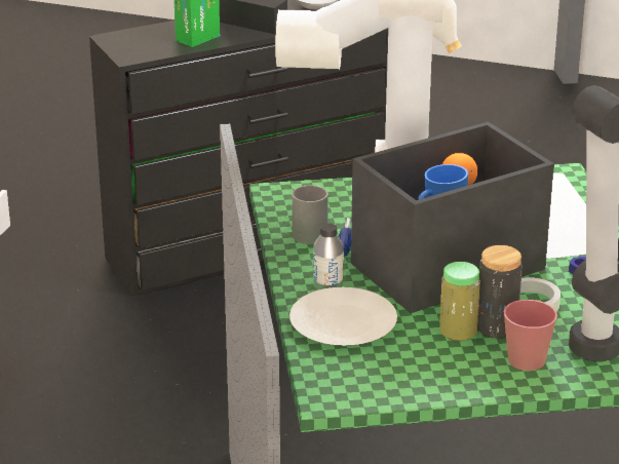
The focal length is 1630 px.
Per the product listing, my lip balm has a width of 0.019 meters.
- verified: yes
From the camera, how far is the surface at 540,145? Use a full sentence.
Relative to the camera, the surface at 540,145 sits at a depth of 4.99 meters.
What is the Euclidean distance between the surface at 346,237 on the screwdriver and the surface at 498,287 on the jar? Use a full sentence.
From the surface at 346,237 on the screwdriver to the surface at 498,287 on the jar it is 0.41 meters.
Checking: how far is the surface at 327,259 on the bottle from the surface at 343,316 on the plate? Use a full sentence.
Going straight from the surface at 327,259 on the bottle to the surface at 343,316 on the plate covers 0.11 meters.
